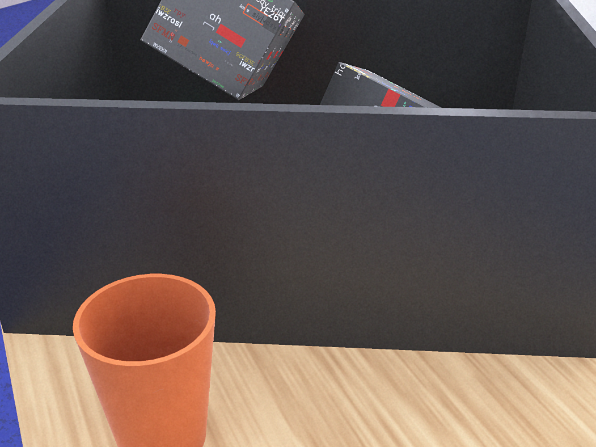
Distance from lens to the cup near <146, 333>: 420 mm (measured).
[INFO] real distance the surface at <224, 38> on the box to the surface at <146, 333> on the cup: 199 mm.
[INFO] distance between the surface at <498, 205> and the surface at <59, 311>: 292 mm.
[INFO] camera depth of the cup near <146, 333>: 420 mm.
